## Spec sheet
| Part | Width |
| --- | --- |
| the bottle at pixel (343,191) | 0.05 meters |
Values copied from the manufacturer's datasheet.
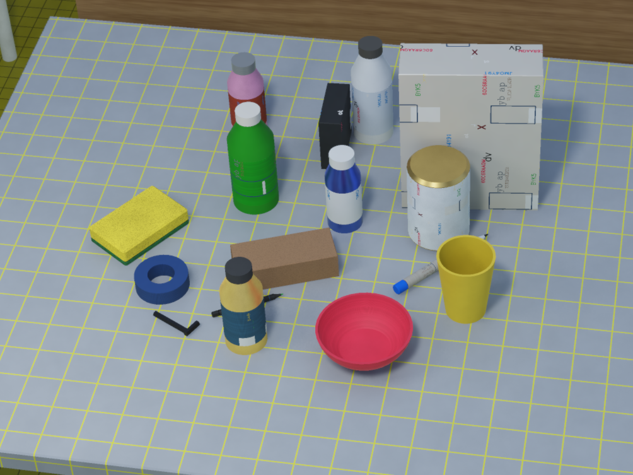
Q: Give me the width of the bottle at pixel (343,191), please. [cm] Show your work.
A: Physical span ≈ 5.0 cm, as given
Answer: 5.0 cm
